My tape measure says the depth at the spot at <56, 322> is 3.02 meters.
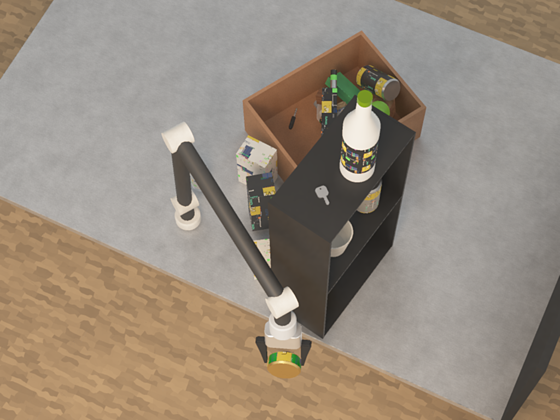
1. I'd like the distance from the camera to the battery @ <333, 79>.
2.63 meters
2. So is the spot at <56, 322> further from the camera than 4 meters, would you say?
Nope
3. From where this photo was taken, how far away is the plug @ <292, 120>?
2.68 meters
